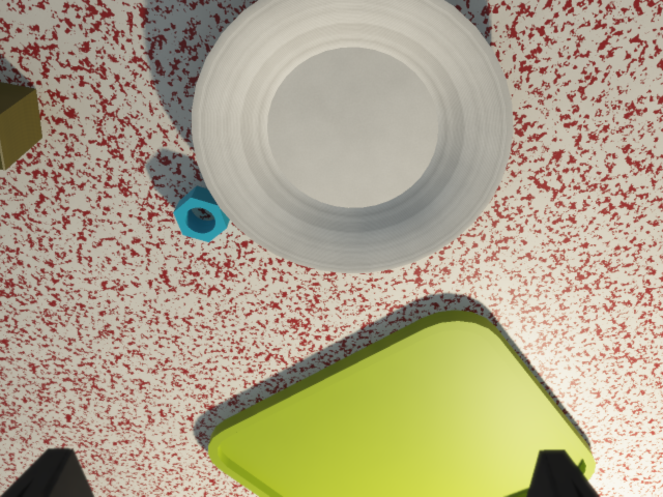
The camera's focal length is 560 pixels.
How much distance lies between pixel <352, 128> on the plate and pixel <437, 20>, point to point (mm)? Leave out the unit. 68
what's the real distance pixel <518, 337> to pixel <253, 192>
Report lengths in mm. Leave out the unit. 202
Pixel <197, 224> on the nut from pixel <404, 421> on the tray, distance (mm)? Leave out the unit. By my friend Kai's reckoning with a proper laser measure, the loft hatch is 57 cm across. 219
